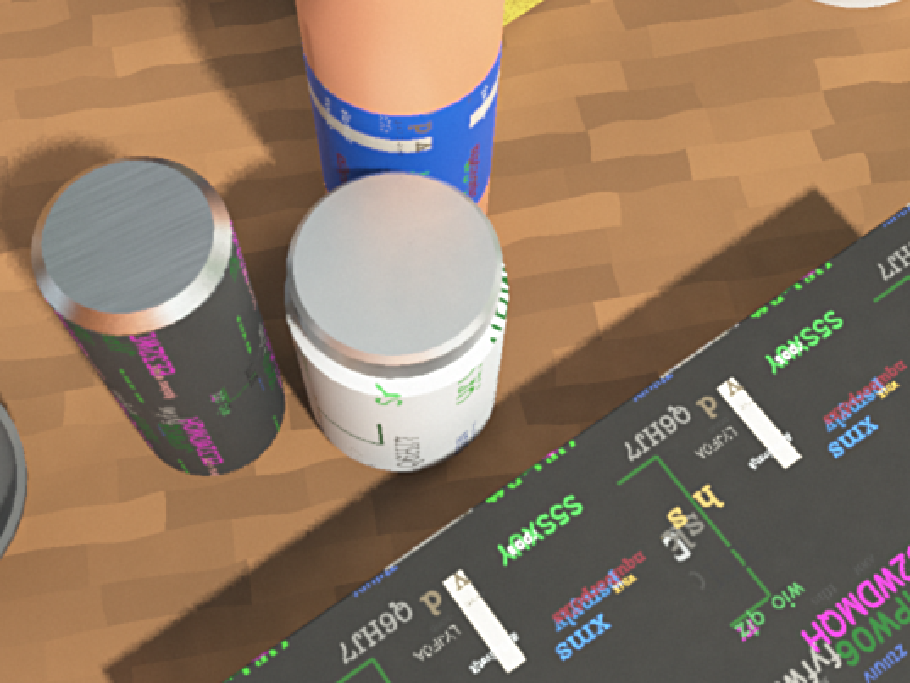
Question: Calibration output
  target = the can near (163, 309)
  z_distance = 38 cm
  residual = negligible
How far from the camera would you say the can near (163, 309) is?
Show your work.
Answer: Distance = 38.0 cm (given)
Answer: 38.0 cm
